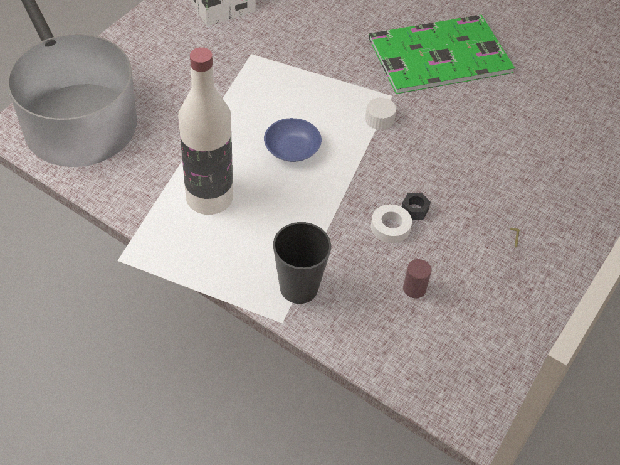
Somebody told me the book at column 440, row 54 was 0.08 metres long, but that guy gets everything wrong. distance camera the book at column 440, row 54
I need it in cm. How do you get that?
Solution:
Physical size: about 22.7 cm
Endpoints: (381, 64), (499, 42)
Size in pixels = sqrt((499 - 381)^2 + (64 - 42)^2) = 120 px
Focal length: about 890 px
Distance from the camera = focal length * physical size / size in pixels = 890 * 22.7 / 120 = 168.4 cm
